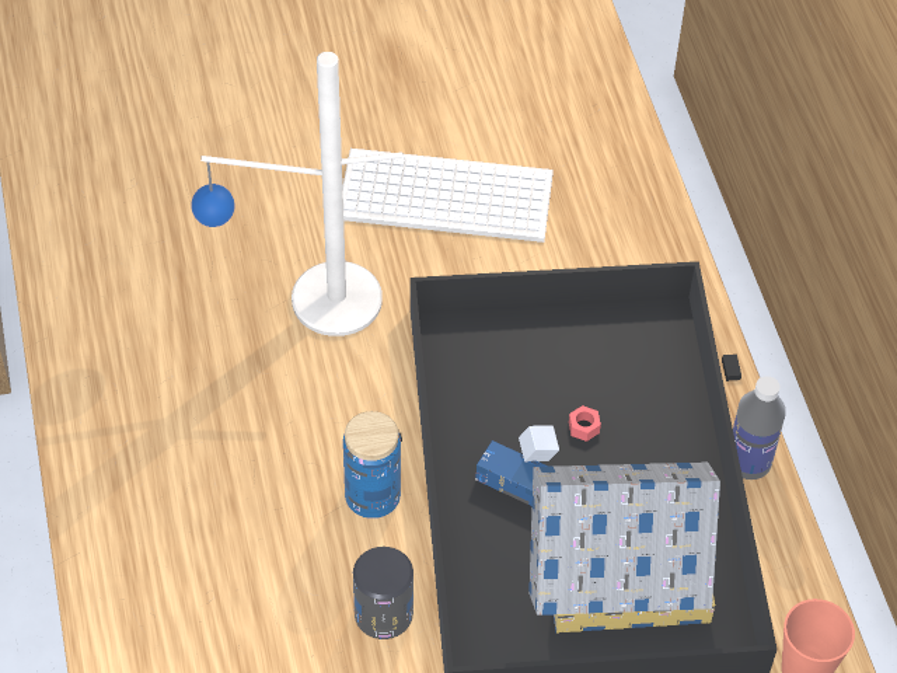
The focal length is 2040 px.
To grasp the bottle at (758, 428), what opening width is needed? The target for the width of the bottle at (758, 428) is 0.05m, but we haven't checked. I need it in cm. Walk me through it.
Depth ≈ 262.3 cm
Opposite edges: (734, 422), (779, 433)
Span in the image = √((779 − 734)² + (433 − 422)²) = 46 px
True span = depth × span in the image / focal length = 262.3 × 46 / 2040 = 5.9 cm
